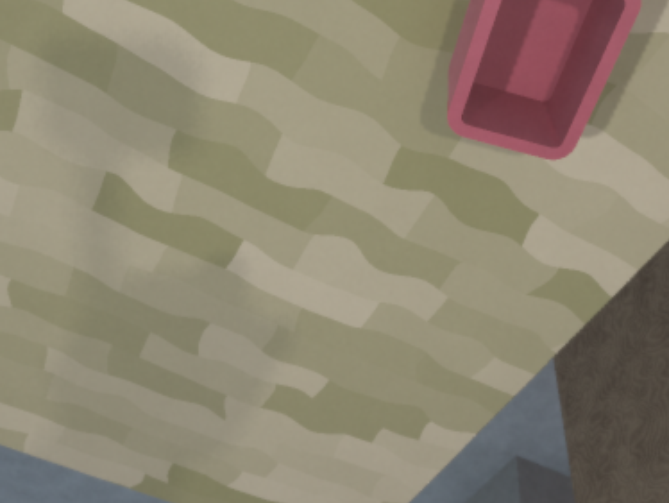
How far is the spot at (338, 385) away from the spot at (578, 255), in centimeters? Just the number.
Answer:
23
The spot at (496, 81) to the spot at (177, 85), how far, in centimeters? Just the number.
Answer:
19.5
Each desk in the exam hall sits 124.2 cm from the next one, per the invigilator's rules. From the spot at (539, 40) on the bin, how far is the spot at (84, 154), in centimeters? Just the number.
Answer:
30.3
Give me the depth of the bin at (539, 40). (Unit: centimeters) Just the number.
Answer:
39.4
